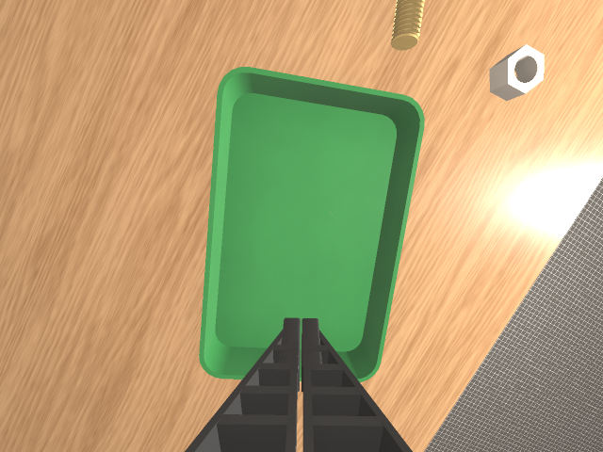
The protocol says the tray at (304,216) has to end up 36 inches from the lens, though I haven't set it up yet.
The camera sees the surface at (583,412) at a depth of 56.1 inches.
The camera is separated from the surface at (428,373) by 9.8 inches.
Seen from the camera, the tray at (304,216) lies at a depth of 8.2 inches.
